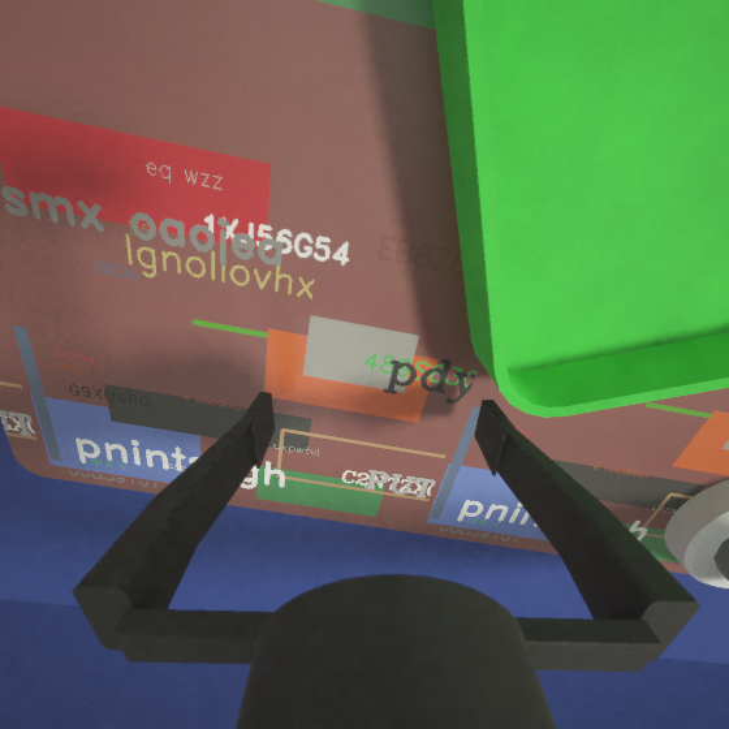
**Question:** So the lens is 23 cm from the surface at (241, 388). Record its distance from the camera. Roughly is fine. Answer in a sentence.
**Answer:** The camera depth at the surface at (241, 388) is 23 cm.

